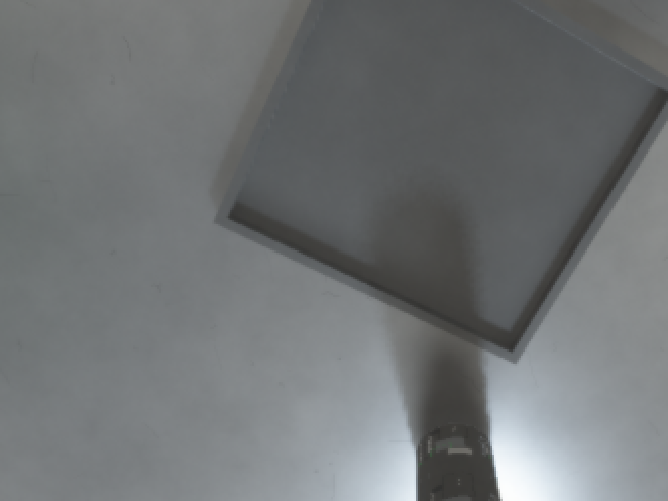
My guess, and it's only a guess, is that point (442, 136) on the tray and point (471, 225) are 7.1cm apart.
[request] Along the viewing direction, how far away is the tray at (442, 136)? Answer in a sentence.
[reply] It's about 38.6cm away.
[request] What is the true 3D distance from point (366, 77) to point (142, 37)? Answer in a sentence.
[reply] They're about 12.2cm apart.
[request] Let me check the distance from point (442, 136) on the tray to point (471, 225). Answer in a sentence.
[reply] My estimate is 5.6cm.
